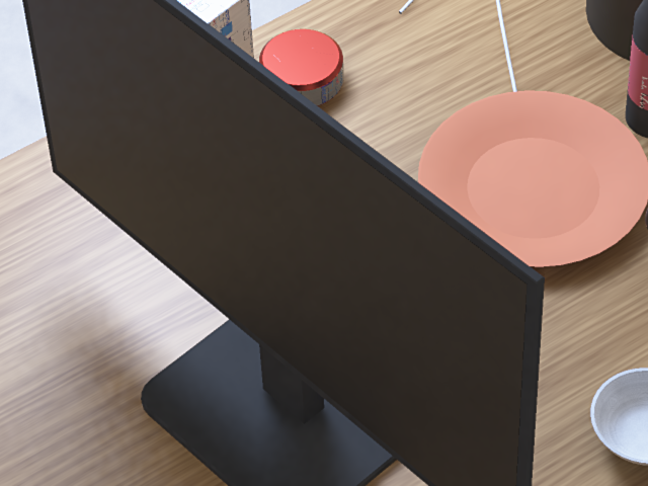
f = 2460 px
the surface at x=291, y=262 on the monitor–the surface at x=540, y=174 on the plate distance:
0.46 meters
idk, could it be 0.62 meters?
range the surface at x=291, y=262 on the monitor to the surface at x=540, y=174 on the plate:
0.46 meters
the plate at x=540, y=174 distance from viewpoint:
2.41 meters
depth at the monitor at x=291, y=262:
2.02 meters
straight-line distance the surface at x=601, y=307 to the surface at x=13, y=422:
0.56 meters
